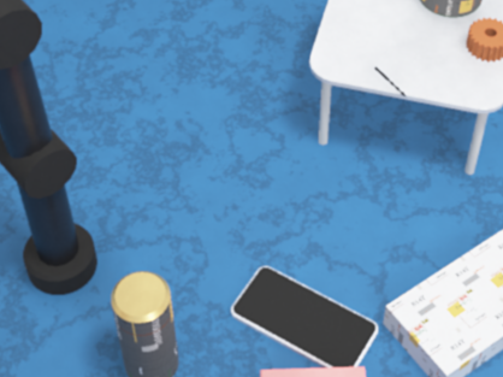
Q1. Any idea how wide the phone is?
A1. 2.6 inches, roughly.

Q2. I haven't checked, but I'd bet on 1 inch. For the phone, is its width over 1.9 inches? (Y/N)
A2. Y.

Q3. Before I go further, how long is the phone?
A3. It's 5.5 inches long.

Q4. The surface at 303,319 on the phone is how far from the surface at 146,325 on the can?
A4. It's about 7.8 inches.

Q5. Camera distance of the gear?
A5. The depth is 45 inches.

